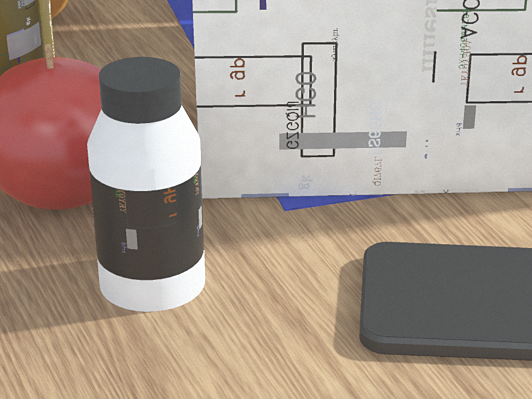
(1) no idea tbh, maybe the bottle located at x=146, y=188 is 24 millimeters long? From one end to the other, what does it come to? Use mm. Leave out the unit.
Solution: 100
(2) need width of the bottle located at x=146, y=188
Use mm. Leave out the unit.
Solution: 42
